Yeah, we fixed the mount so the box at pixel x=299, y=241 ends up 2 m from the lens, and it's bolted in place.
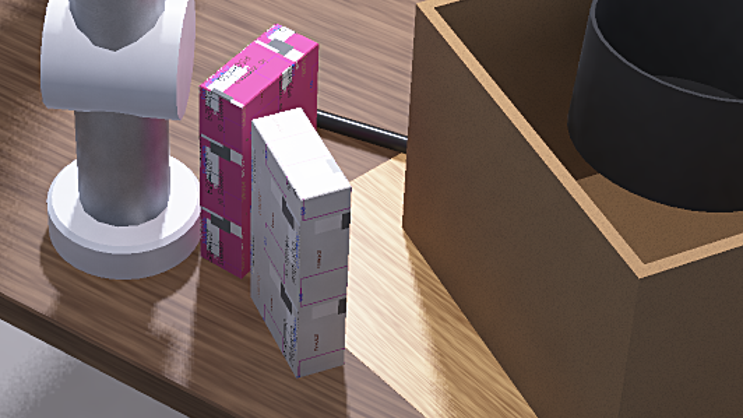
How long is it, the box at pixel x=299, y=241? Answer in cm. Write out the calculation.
Distance ≈ 200.0 cm (given)
Edge pixels: (299, 376), (302, 111)
Size in the image = √((302 − 299)² + (376 − 111)²) = 265 px
Focal length ≈ 2340 px
Real size = distance × size in the image / focal length = 200.0 × 265 / 2340 = 22.6 cm
